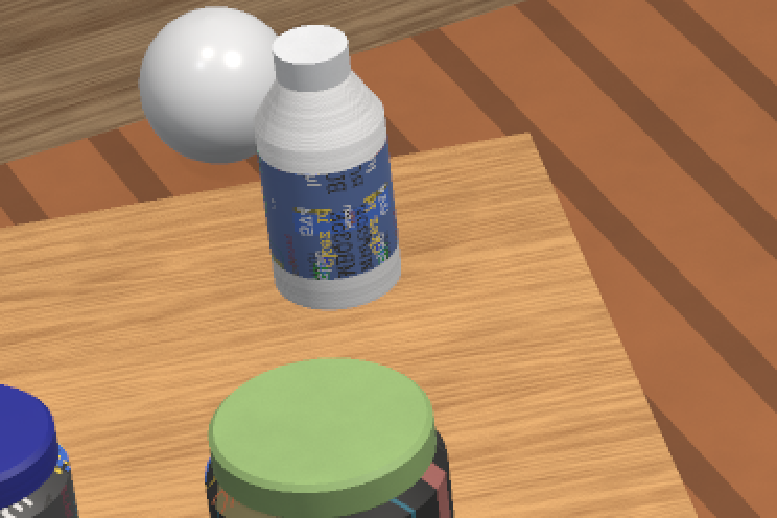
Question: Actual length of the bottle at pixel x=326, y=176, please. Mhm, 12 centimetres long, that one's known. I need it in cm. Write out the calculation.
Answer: Real span = 12.0 cm (as stated)
So the length is 12.0 cm.
